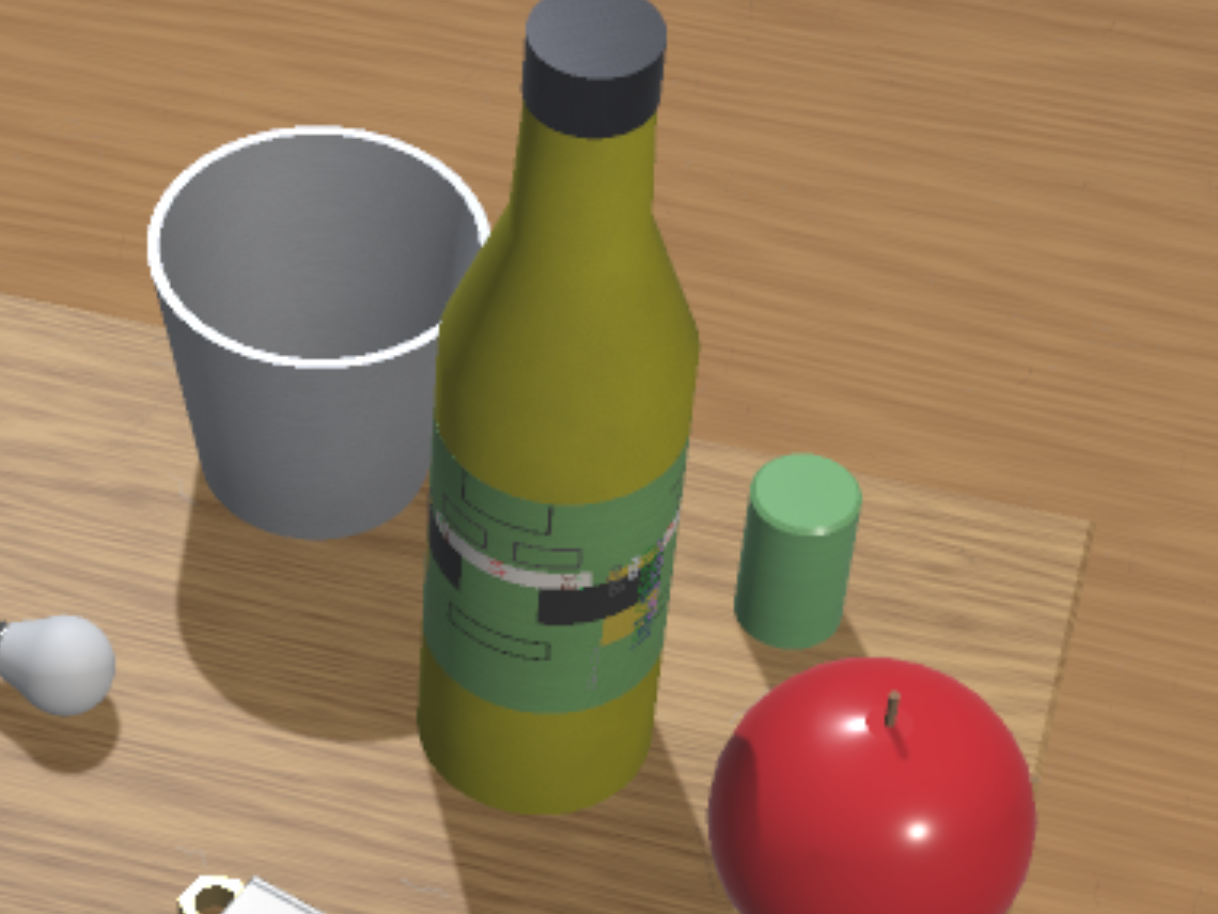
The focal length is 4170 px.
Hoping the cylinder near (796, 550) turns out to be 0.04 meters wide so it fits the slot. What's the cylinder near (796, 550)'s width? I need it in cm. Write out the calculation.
Depth ≈ 105.3 cm
Edge pixels: (744, 542), (852, 560)
Size in the image = √((852 - 744)² + (560 - 542)²) = 109 px
Real size = depth × size in the image / focal length = 105.3 × 109 / 4170 = 2.8 cm
